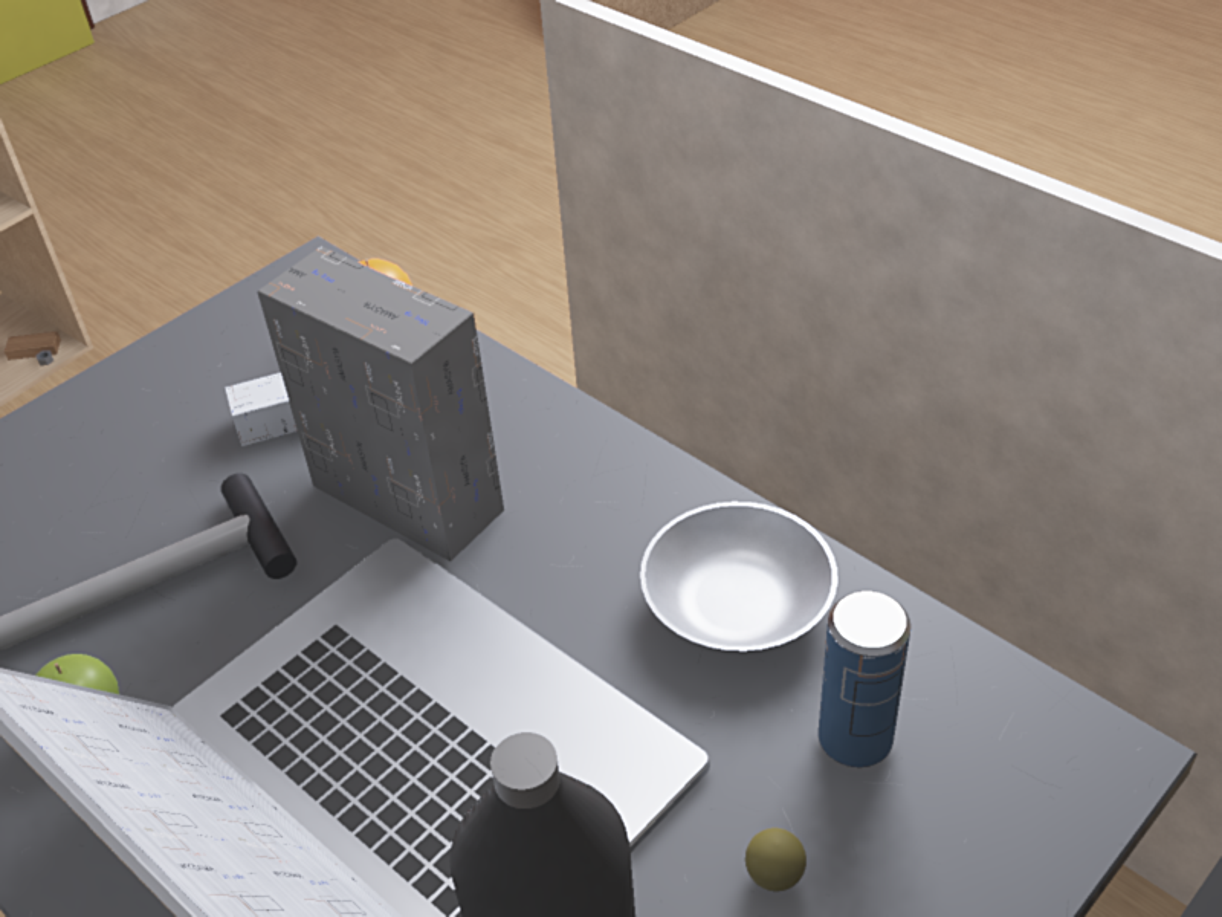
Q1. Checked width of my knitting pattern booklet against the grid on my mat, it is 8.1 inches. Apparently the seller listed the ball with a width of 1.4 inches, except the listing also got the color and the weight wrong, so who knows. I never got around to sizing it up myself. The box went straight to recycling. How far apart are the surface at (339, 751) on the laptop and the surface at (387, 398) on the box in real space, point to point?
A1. Around 10.2 inches.

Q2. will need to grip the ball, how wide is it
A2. Around 1.5 inches.

